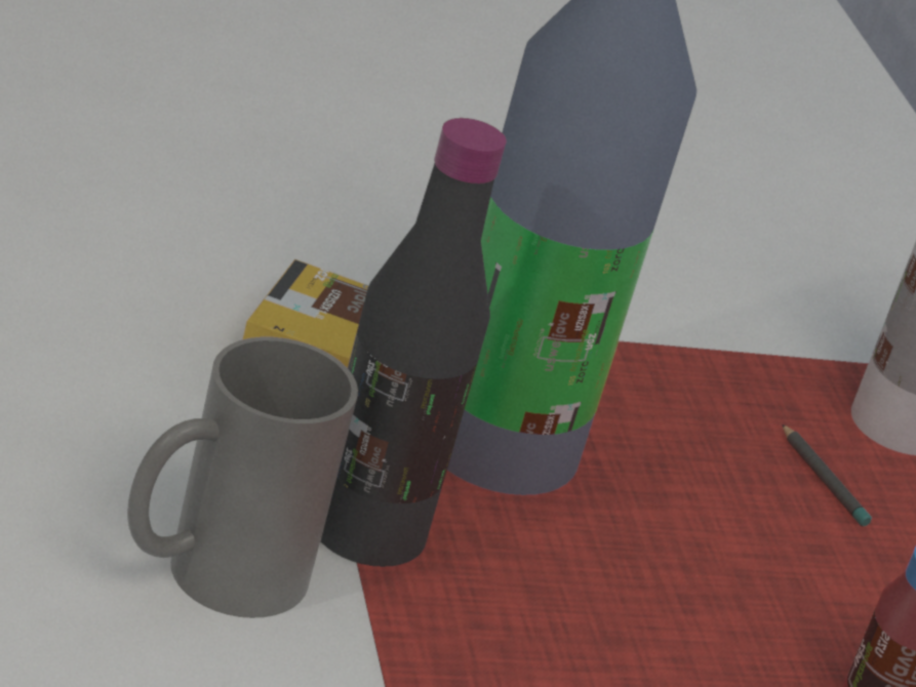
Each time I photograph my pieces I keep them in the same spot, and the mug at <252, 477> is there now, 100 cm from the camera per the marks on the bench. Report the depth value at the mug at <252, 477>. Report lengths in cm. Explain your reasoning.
Depth = 100.0 cm (your figure)
There's nothing to calculate: the depth is 100.0 cm.
